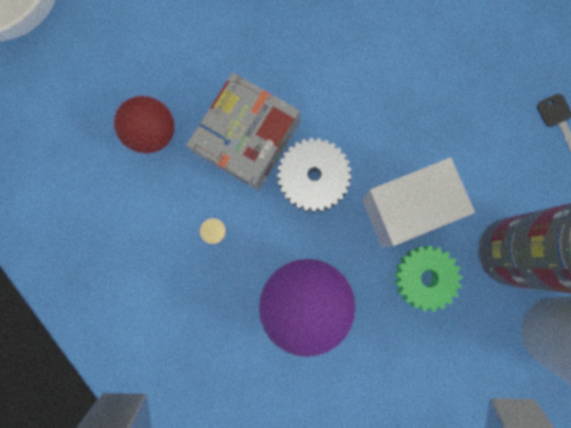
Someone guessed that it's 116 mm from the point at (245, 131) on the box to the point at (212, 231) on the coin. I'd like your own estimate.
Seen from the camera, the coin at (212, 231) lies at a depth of 356 mm.
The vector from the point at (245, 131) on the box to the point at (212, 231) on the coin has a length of 81 mm.
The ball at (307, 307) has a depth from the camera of 282 mm.
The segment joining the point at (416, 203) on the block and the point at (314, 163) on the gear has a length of 82 mm.
